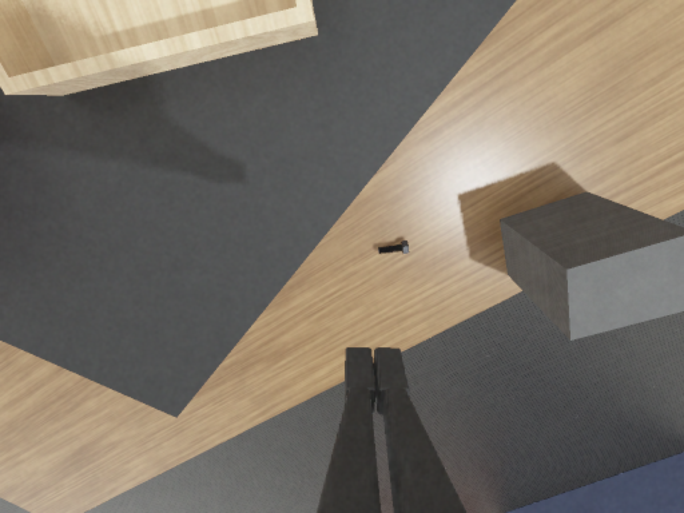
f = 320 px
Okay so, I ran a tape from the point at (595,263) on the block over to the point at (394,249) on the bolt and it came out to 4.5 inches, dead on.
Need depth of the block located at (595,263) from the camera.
6.4 inches
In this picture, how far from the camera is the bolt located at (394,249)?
9.2 inches
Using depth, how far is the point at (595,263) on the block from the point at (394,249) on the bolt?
4.5 inches
